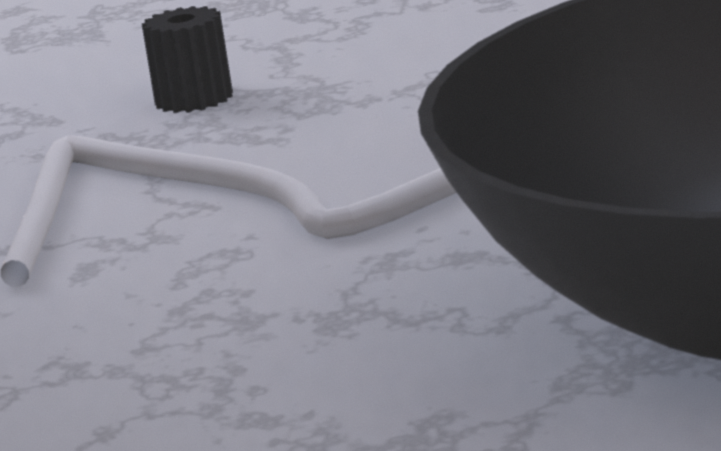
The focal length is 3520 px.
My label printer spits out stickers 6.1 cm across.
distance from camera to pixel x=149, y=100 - 94.6 cm
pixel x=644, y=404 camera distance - 71.4 cm
